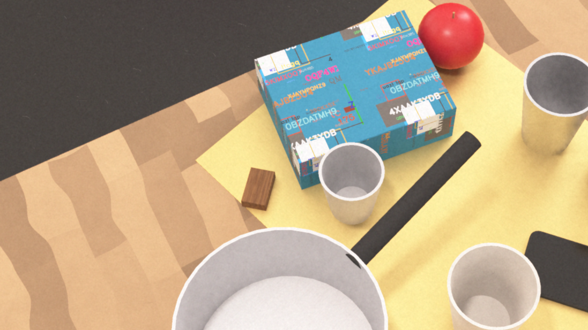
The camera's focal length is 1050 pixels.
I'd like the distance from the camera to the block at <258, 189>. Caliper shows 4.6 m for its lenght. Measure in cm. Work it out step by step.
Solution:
4.6 m can't be right, so I'll go by the picture.
Physical size ≈ 4.6 cm
Endpoints: (253, 208), (263, 169)
Size in pixels = √((263 - 253)² + (208 - 169)²) = 40 px
Distance from the camera = focal length × physical size / size in pixels = 1050 × 4.6 / 40 = 120.8 cm
